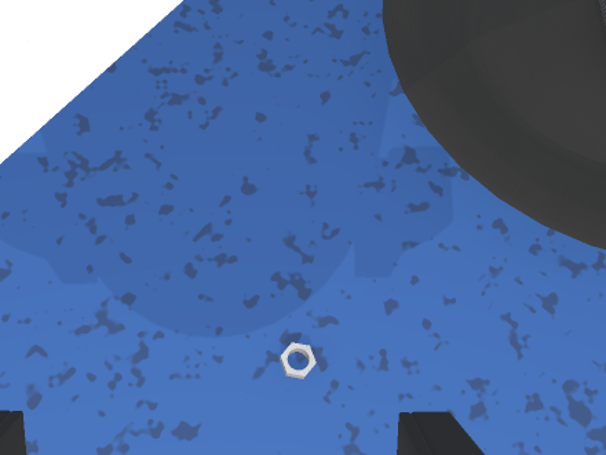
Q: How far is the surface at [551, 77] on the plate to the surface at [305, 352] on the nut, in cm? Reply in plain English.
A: Straight-line distance, the surface at [551, 77] on the plate to the surface at [305, 352] on the nut: 14.1 centimeters.
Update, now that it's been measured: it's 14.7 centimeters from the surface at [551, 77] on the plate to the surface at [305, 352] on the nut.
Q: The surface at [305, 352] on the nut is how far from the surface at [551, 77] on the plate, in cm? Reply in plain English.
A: The direct distance between the surface at [551, 77] on the plate and the surface at [305, 352] on the nut works out to 14.7 centimeters.
